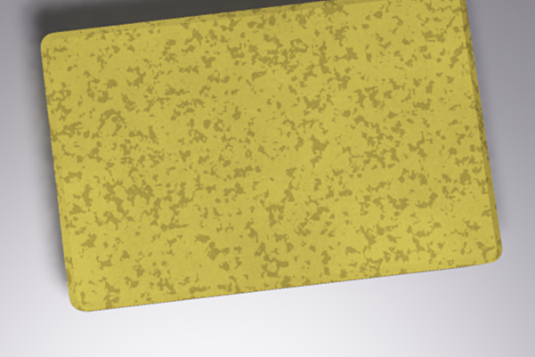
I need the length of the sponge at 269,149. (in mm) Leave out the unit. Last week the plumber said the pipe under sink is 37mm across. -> 109
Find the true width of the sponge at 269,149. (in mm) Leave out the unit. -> 71
